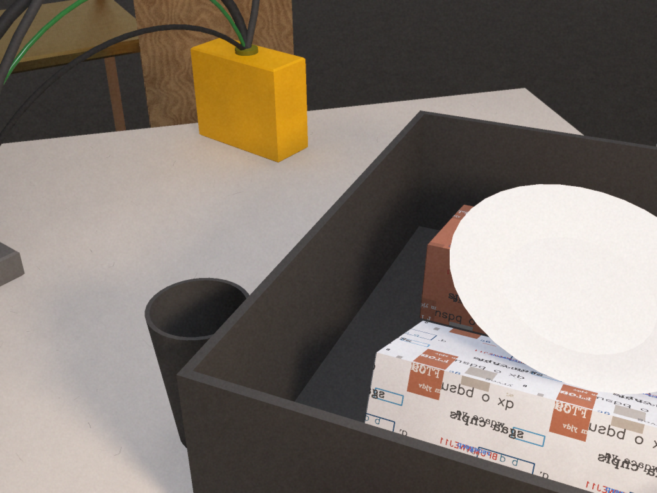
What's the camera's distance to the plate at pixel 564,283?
55.7 centimetres

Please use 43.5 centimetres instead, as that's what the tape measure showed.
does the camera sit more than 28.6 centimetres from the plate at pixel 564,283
yes

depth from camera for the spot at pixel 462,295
40.7 centimetres

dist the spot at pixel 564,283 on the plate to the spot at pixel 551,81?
192.6 centimetres

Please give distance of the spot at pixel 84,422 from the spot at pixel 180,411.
7.2 centimetres

